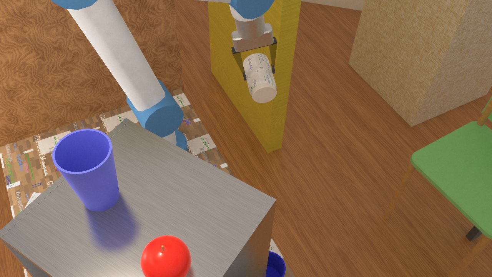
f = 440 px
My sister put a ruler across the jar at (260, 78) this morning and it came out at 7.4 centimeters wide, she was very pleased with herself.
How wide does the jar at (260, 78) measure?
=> 7.4 centimeters
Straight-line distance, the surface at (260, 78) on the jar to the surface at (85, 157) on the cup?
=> around 68.7 centimeters
